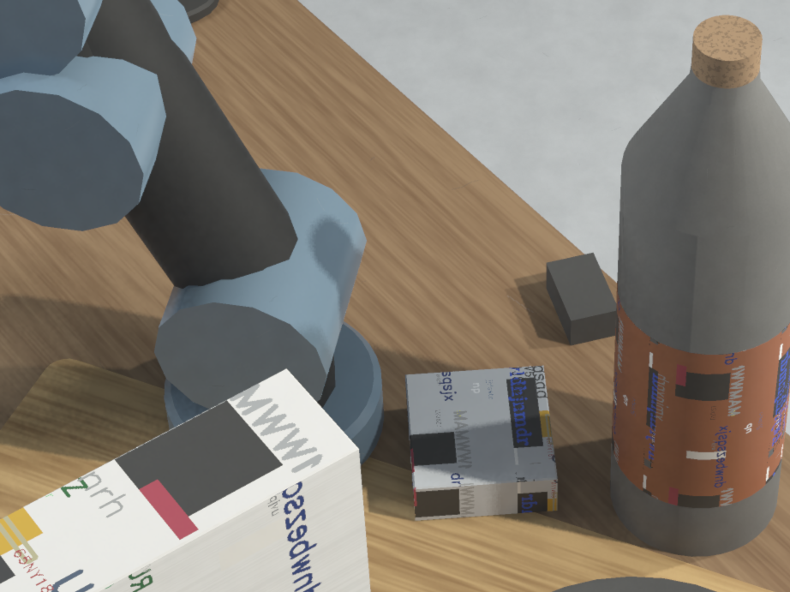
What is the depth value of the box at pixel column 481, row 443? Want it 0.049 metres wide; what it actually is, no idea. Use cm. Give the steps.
True size ~ 7.4 cm
Edges: (409, 447), (552, 437)
Size in pixels = sqrt((552 - 409)**2 + (447 - 437)**2) = 143 px
Focal length ~ 2520 px
Distance = focal length * true size / size in pixels = 2520 * 7.4 / 143 = 130.4 cm
